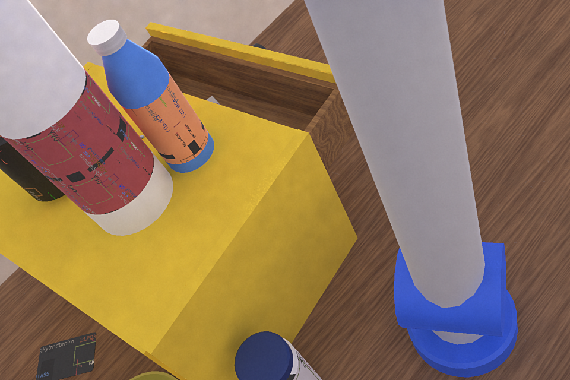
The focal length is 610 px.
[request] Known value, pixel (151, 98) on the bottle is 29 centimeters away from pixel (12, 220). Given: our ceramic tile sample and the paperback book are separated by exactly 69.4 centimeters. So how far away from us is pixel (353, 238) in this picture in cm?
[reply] 86.8 centimeters.
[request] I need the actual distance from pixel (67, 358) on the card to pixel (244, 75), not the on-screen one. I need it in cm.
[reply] 50.6 centimeters.
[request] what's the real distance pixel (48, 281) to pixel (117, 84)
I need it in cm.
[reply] 24.8 centimeters.
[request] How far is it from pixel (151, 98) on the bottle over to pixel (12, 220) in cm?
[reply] 29 centimeters.
